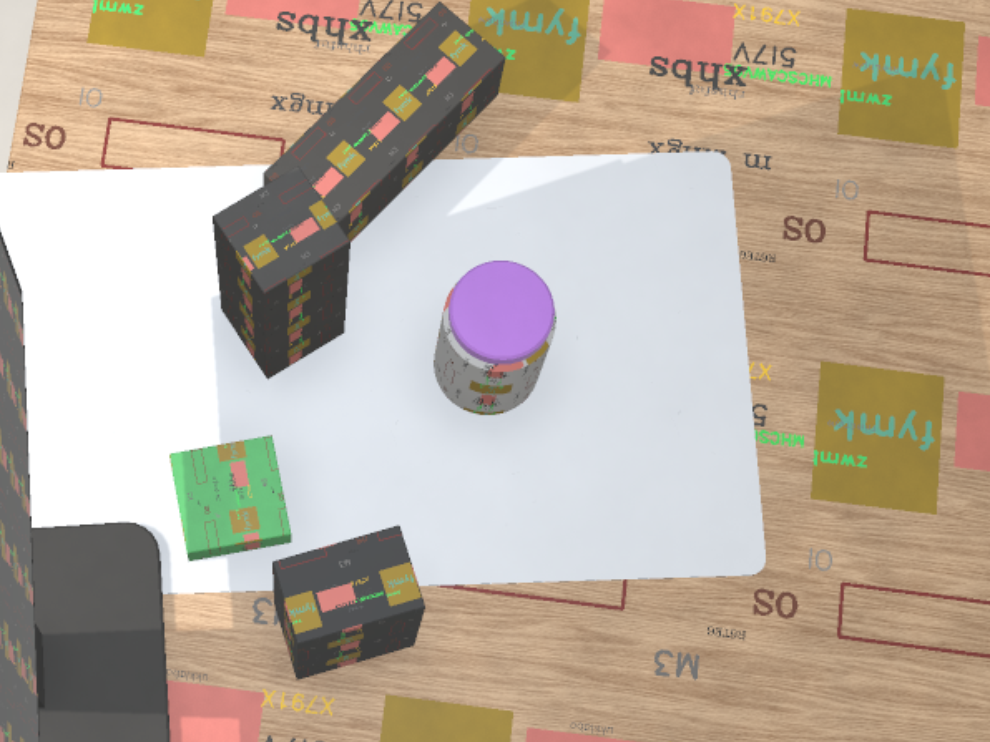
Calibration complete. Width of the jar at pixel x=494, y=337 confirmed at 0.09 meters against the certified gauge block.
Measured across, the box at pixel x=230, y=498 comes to 0.09 meters.
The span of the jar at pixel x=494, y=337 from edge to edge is 0.09 meters.
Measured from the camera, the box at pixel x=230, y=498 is 1.86 meters away.
